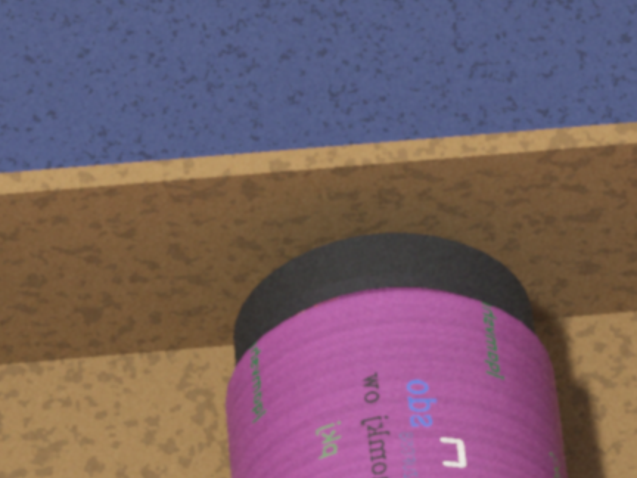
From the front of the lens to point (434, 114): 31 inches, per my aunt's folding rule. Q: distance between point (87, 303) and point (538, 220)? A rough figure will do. ~3 inches
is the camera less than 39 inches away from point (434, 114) yes
